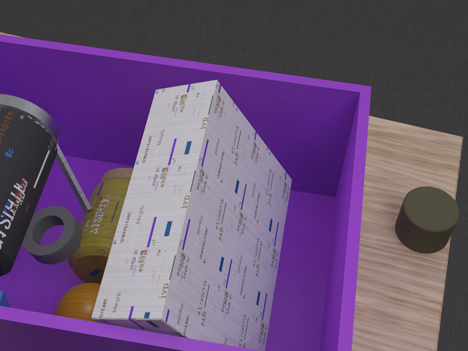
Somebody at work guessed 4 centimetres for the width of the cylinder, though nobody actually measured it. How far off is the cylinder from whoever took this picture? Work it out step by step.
True size: about 5.8 cm
Edges: (401, 207), (452, 232)
Size in the image = sqrt((452 - 401)^2 + (232 - 207)^2) = 57 px
Focal length: about 730 px
Depth = focal length * true size / size in the image = 730 * 5.8 / 57 = 74.3 cm
